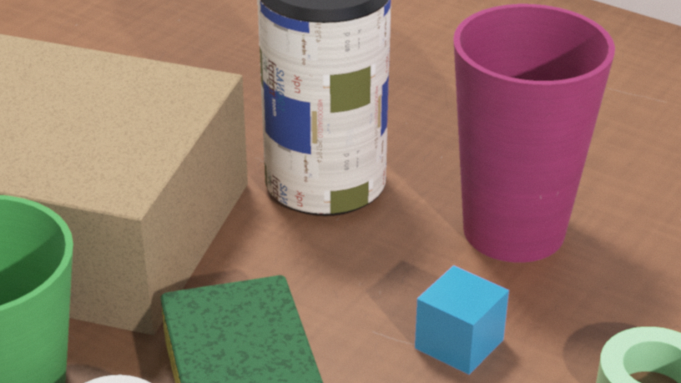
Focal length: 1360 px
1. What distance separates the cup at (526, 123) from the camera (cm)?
Roughly 63.5 centimetres
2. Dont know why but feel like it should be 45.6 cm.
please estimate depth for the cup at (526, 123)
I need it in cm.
Roughly 63.5 centimetres
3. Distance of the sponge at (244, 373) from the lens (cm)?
Roughly 58.8 centimetres
